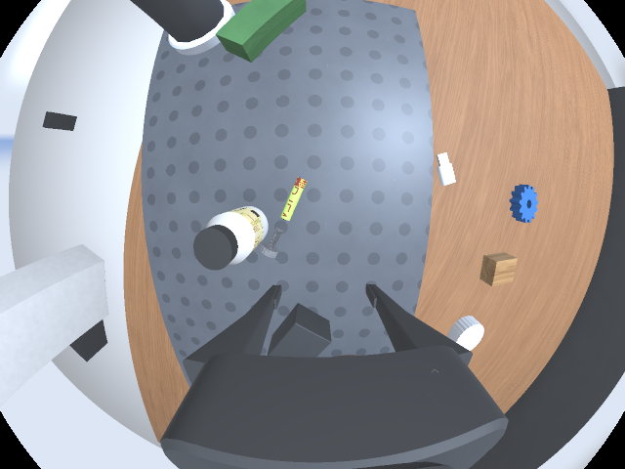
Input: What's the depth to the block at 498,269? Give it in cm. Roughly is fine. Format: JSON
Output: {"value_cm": 21}
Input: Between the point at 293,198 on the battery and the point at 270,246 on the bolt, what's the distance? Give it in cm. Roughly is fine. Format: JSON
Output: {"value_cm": 5}
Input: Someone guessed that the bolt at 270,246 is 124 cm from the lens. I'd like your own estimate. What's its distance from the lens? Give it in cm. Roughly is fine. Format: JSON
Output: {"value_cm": 22}
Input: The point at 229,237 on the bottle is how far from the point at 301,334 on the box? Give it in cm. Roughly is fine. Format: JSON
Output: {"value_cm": 13}
